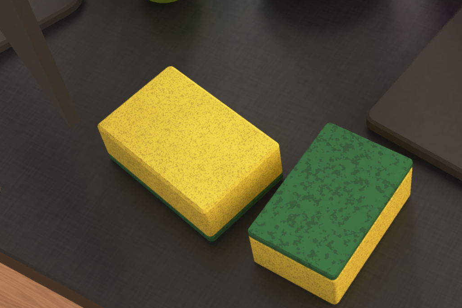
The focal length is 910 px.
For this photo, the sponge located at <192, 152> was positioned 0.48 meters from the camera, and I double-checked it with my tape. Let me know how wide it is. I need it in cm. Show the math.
Depth ≈ 48.0 cm, as given
Edge pixels: (154, 194), (227, 106)
Size in pixels = √((227 - 154)² + (194 - 106)²) = 114 px
Physical size = depth · size in pixels / focal length = 48.0 · 114 / 910 = 6.0 cm
